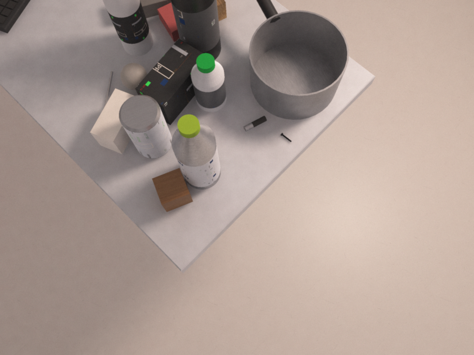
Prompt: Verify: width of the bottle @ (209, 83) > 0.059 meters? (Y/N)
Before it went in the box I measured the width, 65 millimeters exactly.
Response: Y

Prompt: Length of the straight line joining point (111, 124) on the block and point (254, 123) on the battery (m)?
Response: 0.299 meters

